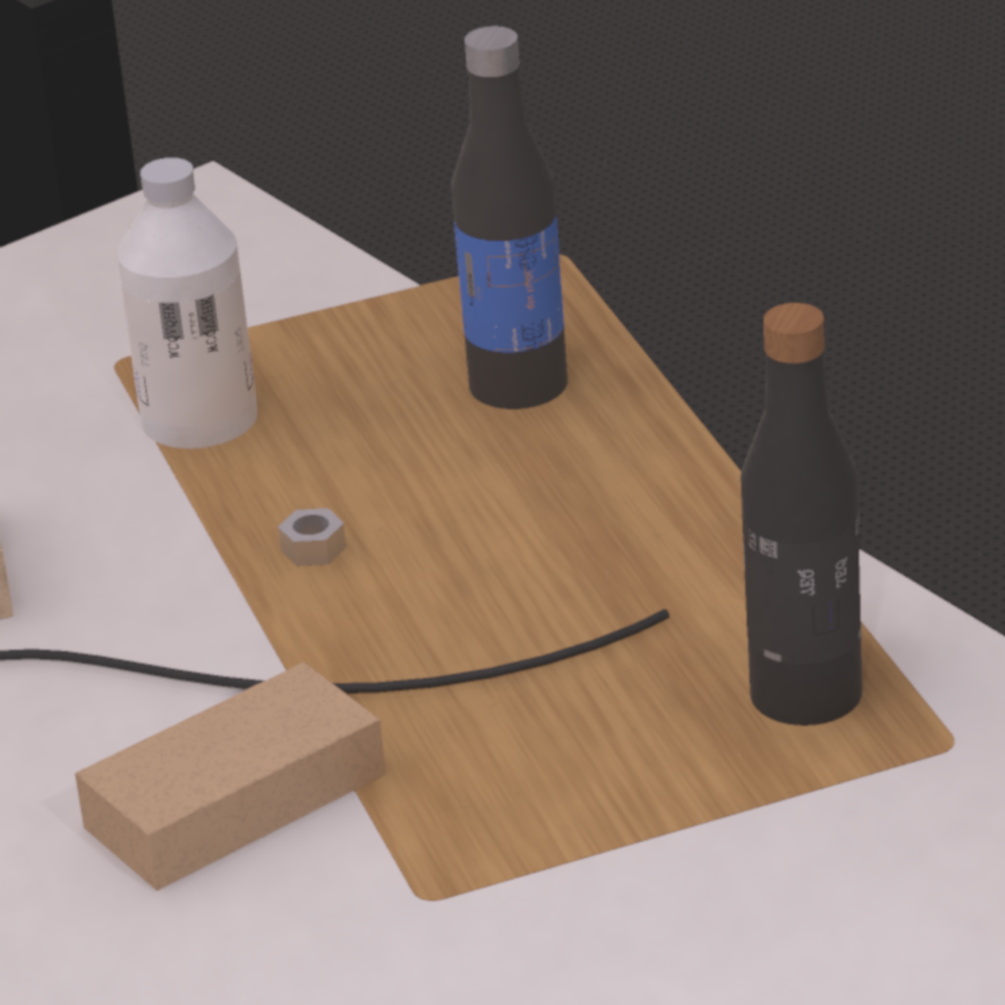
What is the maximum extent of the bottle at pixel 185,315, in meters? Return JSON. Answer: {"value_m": 0.18}
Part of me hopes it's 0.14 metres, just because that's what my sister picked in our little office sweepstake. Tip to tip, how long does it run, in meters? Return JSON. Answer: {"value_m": 0.18}
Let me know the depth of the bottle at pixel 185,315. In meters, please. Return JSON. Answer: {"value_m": 2.25}
